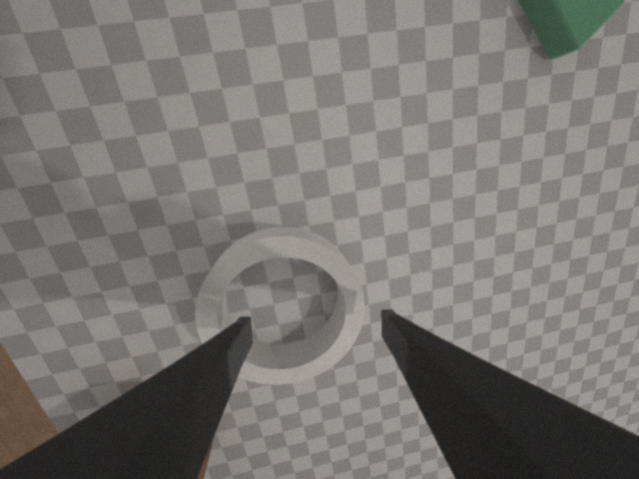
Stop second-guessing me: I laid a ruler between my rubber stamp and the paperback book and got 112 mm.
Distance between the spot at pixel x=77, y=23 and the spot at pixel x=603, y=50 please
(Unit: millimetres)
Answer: 296 mm
